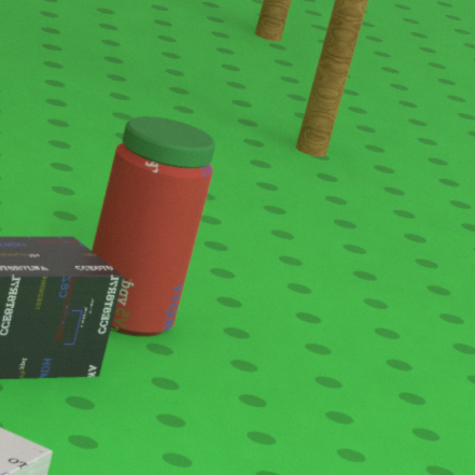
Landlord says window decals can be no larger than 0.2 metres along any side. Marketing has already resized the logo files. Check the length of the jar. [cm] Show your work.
Depth: about 172.1 cm
Edge pixels: (121, 333), (174, 121)
Apparent span = sqrt((174 - 121)^2 + (333 - 121)^2) = 219 px
Focal length: about 2520 px
Actual span = depth * apparent span / focal length = 172.1 * 219 / 2520 = 15.0 cm
